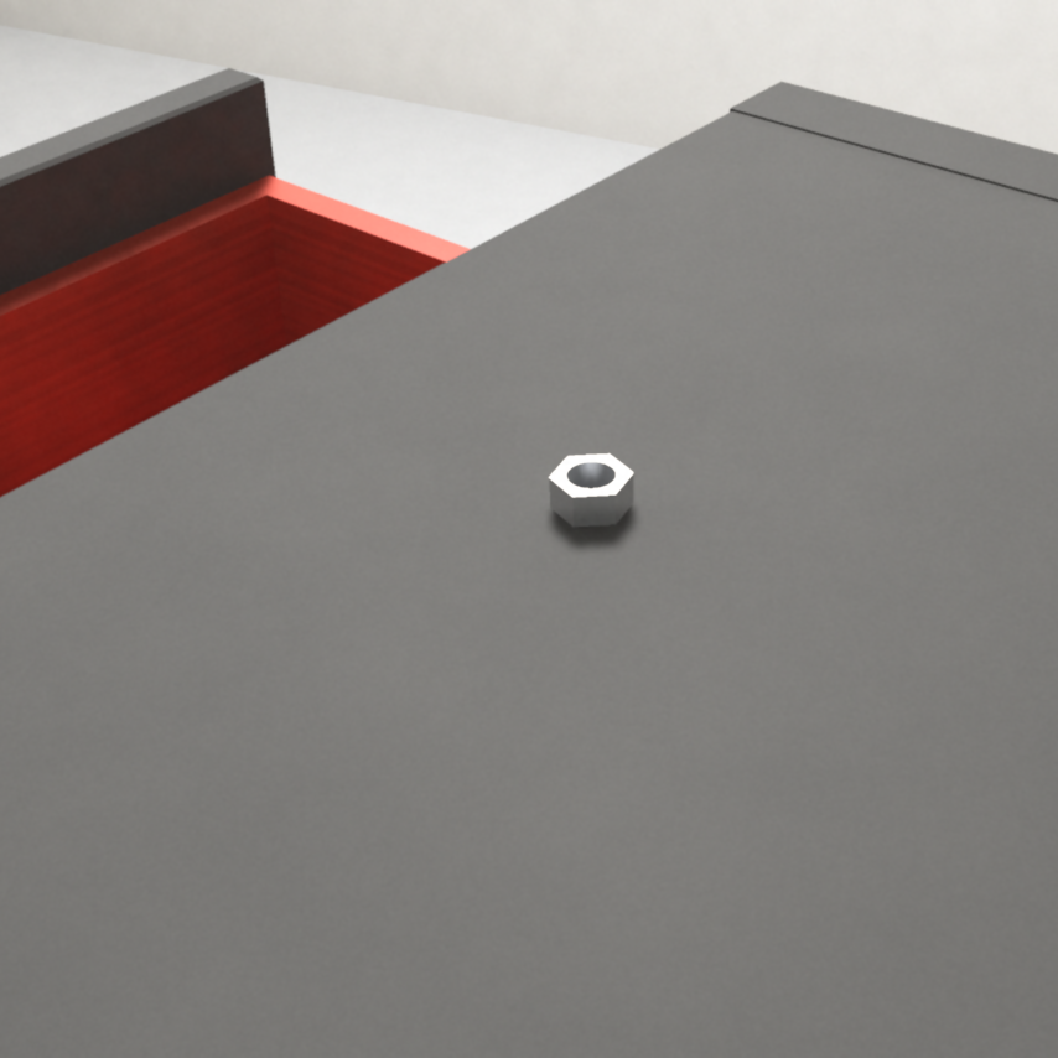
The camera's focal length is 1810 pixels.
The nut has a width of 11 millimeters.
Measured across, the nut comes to 11 millimeters.
